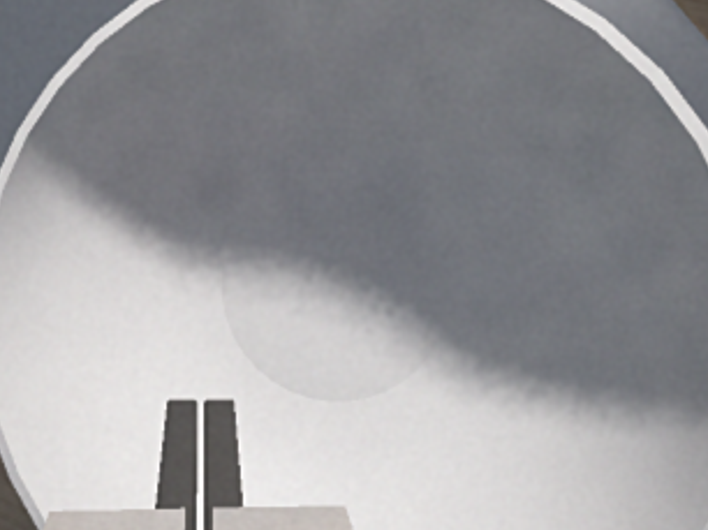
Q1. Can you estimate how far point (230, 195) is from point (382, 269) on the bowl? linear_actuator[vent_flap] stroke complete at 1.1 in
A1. approximately 2.2 in

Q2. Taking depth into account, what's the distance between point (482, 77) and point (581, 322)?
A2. approximately 2.9 in

